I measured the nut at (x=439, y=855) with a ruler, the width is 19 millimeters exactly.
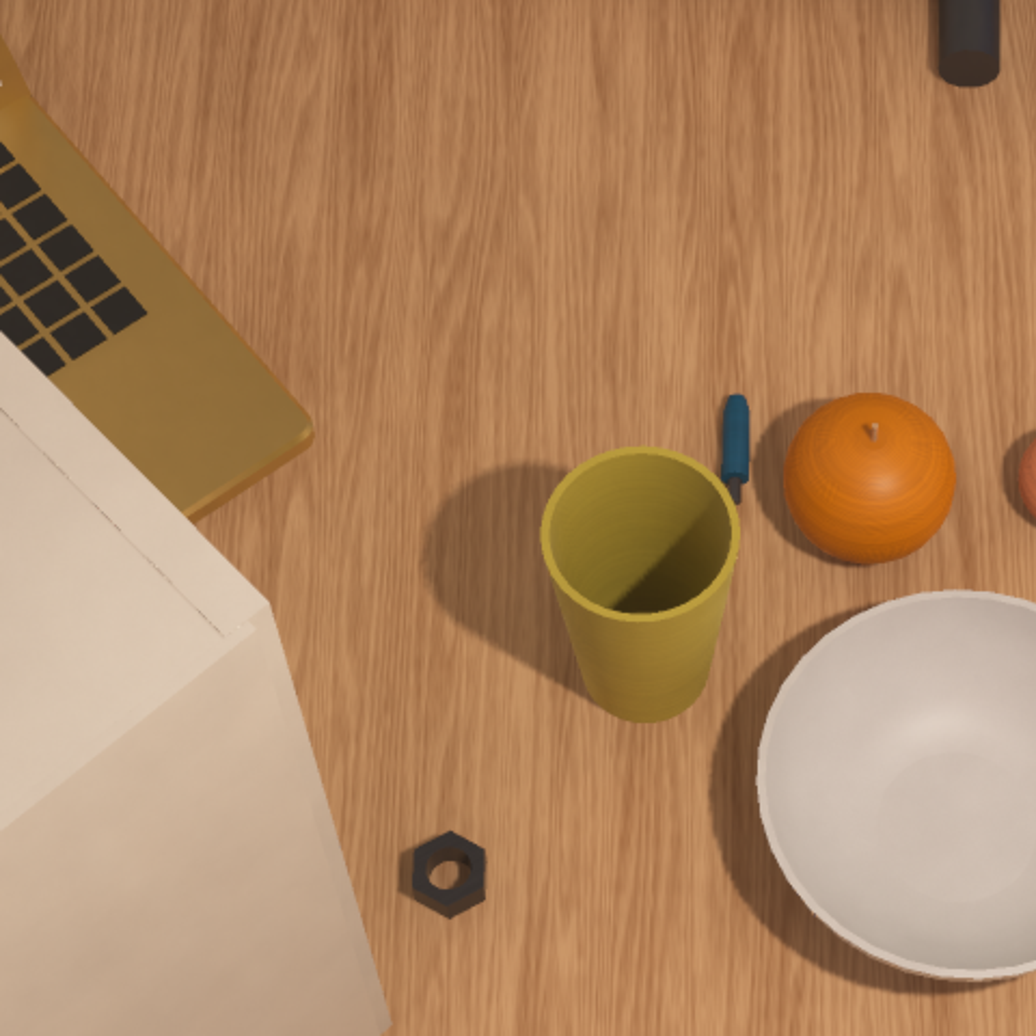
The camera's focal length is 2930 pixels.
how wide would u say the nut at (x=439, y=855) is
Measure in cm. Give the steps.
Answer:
Physical size = 1.9 cm, as given
No estimate is needed, so the answer is 1.9 cm.
